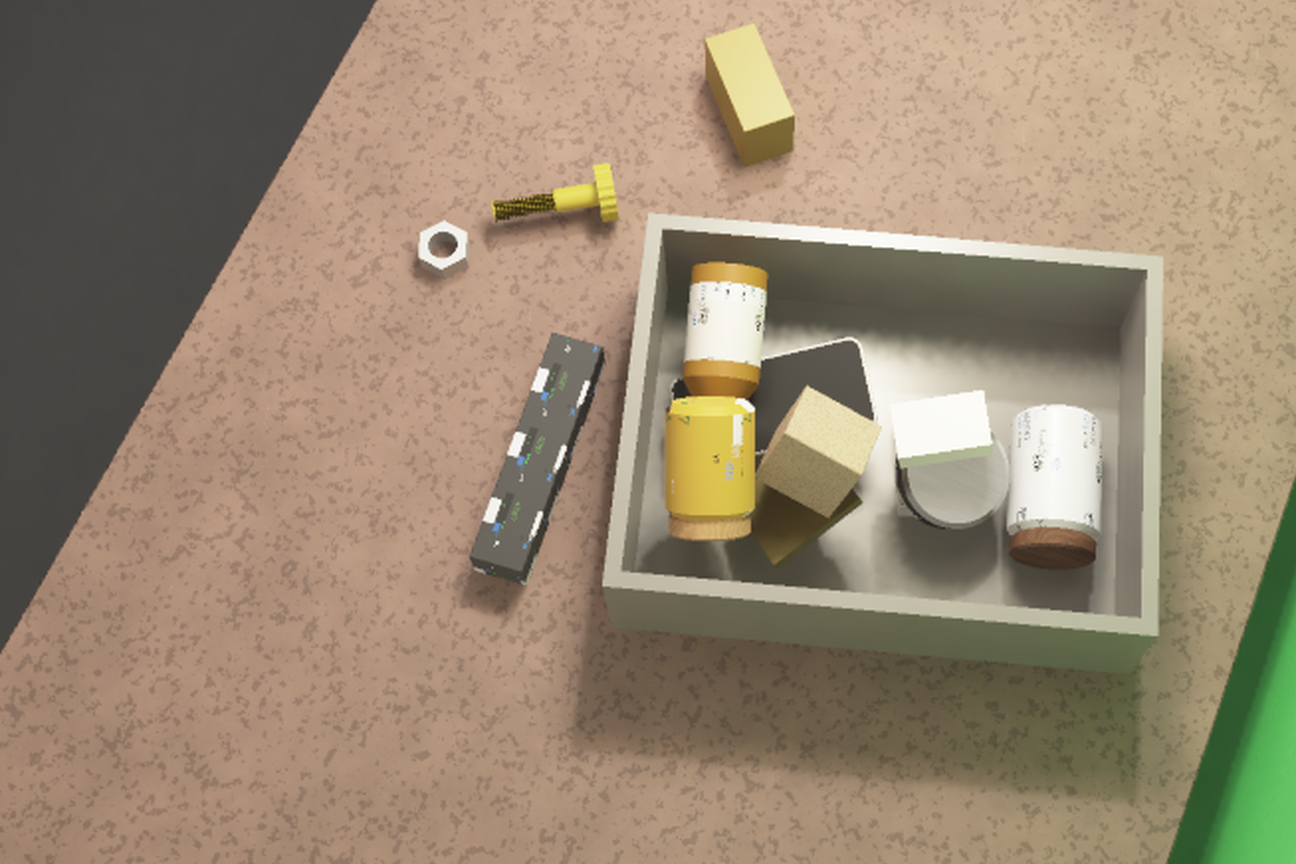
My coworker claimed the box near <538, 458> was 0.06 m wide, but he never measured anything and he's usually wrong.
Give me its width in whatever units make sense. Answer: 0.05 m
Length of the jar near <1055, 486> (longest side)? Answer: 0.12 m
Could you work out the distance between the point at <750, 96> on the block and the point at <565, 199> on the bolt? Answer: 0.18 m
